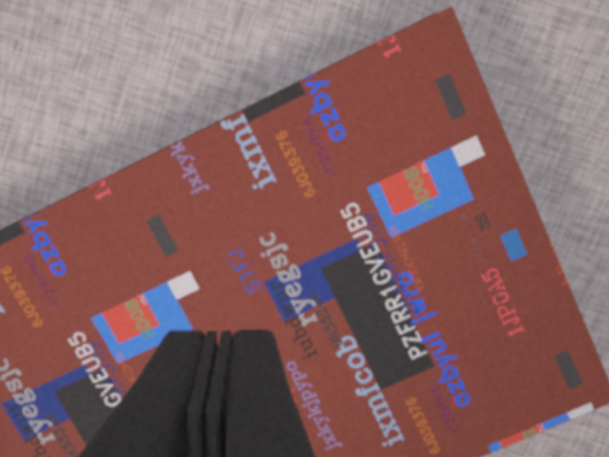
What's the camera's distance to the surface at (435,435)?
23.4 cm
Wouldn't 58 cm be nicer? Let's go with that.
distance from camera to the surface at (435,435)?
23.4 cm
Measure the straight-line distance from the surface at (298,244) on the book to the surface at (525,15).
11.7 cm
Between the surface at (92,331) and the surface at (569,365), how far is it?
17.6 cm
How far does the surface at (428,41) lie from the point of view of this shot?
19.7 cm
